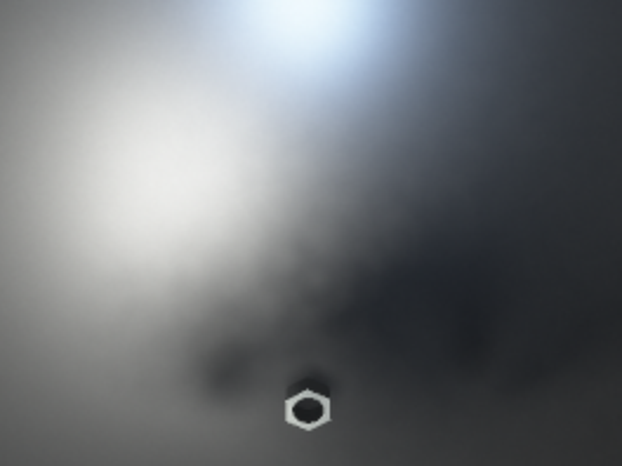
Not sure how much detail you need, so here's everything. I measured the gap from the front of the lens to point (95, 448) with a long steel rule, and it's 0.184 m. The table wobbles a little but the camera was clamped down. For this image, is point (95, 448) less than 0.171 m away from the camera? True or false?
False.

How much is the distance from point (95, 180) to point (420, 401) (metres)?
0.097

